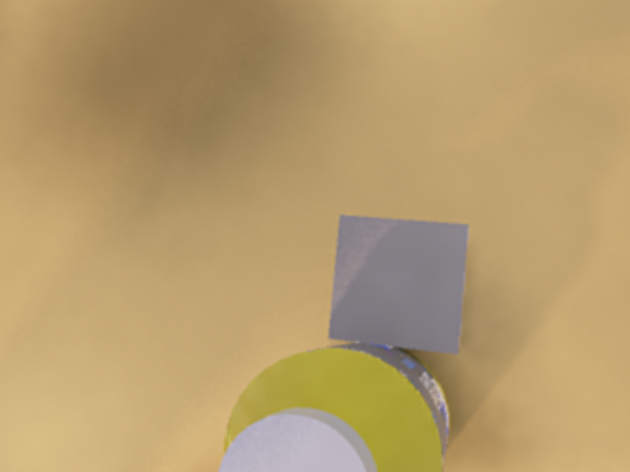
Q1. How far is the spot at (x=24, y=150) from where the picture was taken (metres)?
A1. 0.325 m

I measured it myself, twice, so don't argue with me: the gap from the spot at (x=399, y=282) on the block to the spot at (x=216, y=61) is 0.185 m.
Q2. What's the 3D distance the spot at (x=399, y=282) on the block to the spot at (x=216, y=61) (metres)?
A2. 0.185 m

